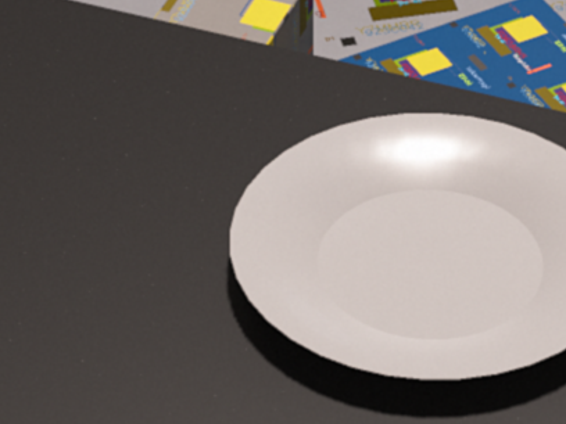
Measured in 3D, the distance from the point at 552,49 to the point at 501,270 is 0.4 metres.
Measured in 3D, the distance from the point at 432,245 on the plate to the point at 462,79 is 0.3 metres.
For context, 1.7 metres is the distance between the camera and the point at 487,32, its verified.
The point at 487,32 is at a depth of 1.7 metres.
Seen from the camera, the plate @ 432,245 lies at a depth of 1.4 metres.
